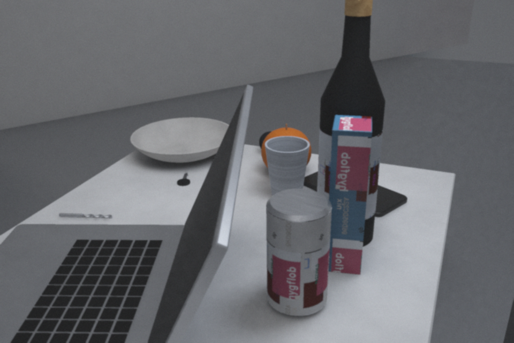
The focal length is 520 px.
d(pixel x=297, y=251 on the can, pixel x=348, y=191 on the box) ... 10.3 centimetres
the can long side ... 13.2 centimetres
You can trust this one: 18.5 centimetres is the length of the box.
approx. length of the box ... 18.5 centimetres
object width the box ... 4 centimetres
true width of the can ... 6.3 centimetres
